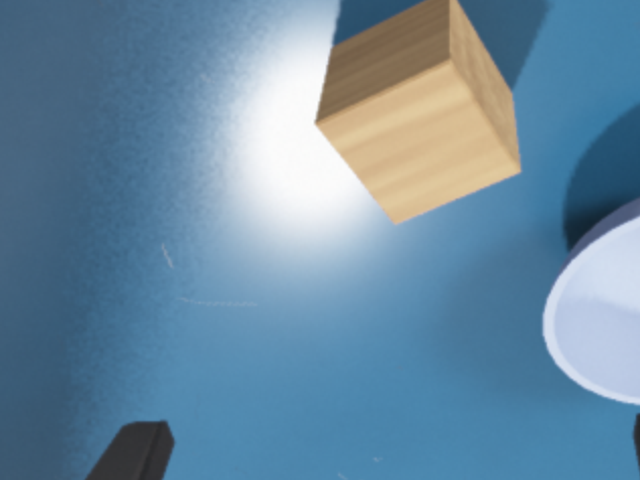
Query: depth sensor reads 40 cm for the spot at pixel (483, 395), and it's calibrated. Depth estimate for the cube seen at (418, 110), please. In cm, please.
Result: 23.1
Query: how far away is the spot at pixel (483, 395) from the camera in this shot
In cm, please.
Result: 40
